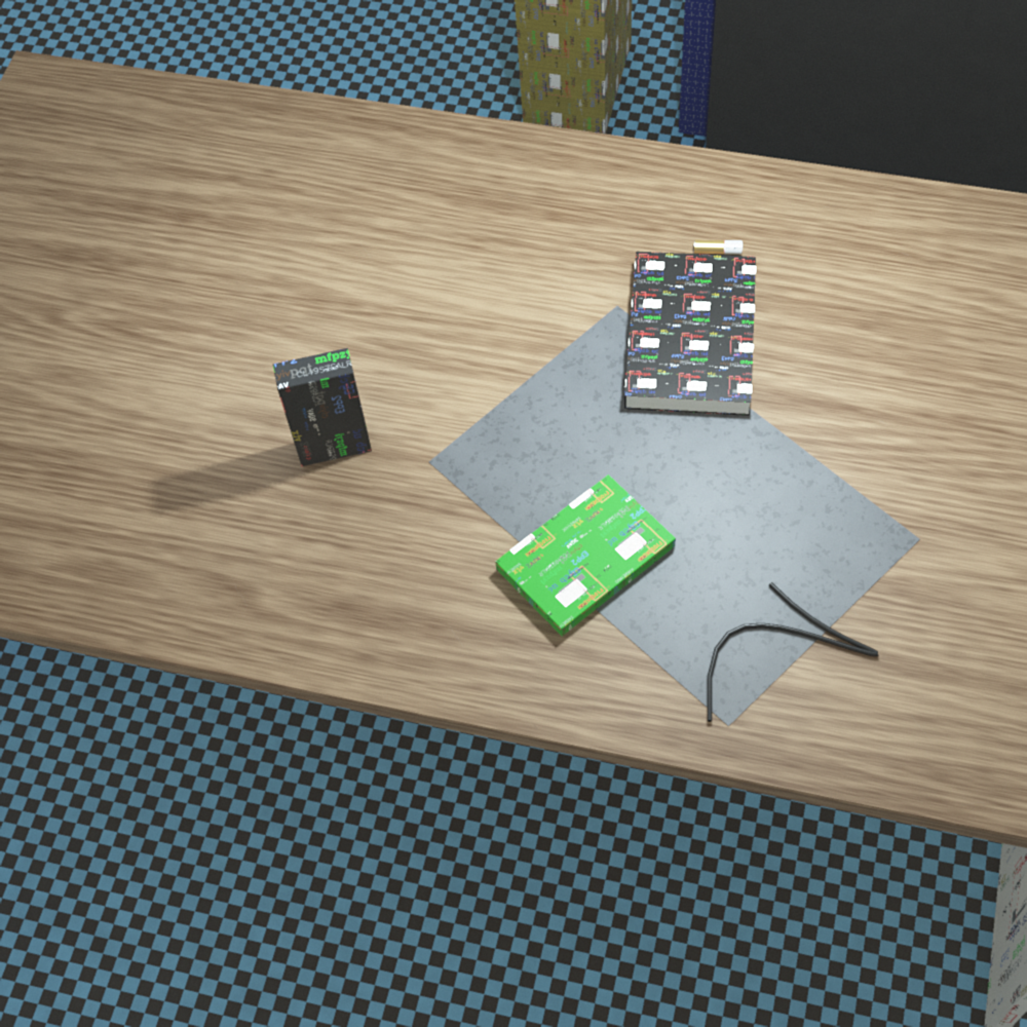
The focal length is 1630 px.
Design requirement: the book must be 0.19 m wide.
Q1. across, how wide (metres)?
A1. 0.16 m

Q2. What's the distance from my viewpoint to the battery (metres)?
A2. 2.23 m

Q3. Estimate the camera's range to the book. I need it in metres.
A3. 2.14 m

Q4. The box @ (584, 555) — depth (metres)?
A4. 1.99 m

